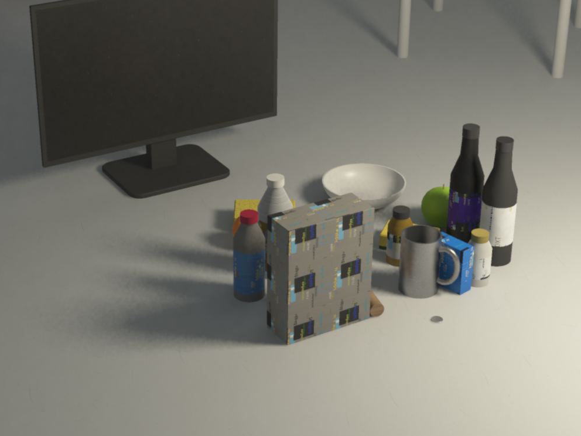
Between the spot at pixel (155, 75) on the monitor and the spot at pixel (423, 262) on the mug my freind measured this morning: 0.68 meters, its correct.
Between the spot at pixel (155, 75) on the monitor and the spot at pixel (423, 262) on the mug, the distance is 0.68 meters.
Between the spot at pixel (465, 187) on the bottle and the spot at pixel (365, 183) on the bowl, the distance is 0.32 meters.
